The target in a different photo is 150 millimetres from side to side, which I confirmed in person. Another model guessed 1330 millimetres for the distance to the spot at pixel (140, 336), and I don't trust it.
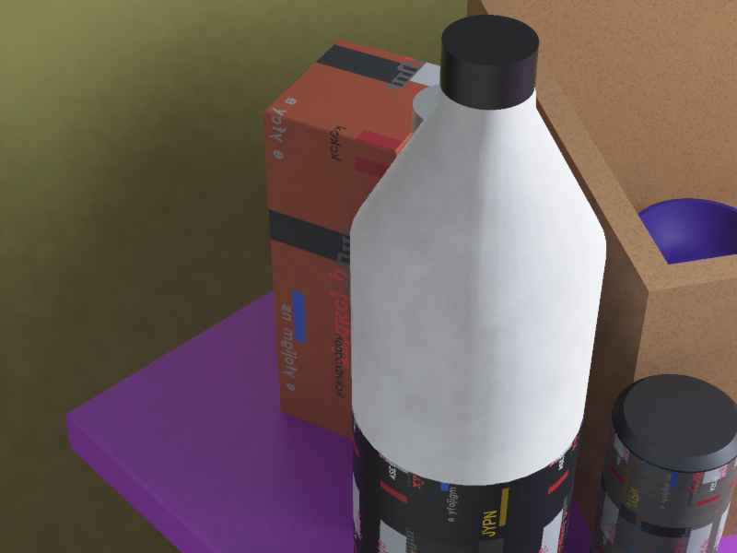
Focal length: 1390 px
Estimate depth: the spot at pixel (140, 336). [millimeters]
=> 1020 millimetres
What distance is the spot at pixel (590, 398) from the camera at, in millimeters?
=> 642 millimetres
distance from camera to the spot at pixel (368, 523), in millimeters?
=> 539 millimetres
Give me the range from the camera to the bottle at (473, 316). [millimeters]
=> 442 millimetres
